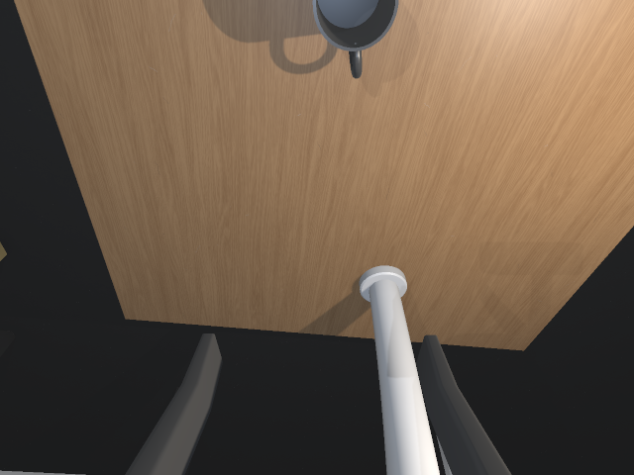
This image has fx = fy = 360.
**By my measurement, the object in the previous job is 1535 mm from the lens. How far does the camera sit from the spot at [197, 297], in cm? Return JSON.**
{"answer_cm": 72.6}

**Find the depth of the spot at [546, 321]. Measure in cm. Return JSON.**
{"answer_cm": 76.9}

